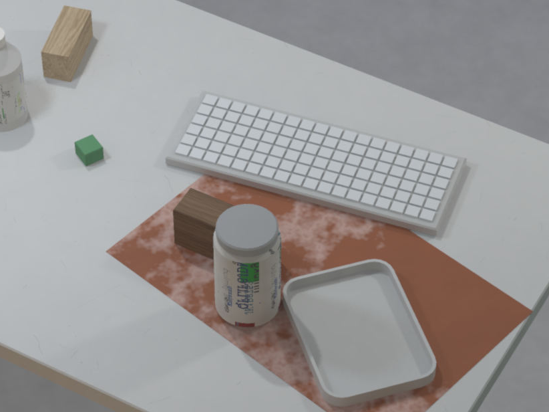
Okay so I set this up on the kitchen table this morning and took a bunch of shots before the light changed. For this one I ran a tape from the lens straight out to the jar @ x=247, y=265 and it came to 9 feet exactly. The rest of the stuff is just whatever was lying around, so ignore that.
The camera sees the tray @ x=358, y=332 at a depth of 9.3 feet.
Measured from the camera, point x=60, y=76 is 10.4 feet away.
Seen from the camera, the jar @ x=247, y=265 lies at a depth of 9 feet.
